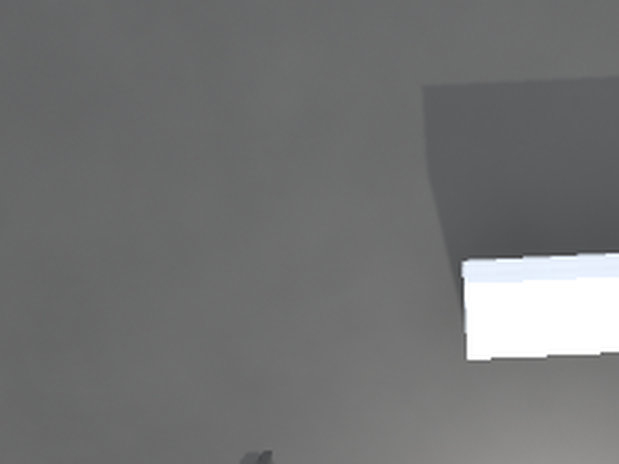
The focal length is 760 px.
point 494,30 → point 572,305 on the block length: 10.8 cm
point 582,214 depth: 30.1 cm
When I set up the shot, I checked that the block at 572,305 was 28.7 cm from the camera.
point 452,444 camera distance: 34.7 cm
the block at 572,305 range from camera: 28.7 cm
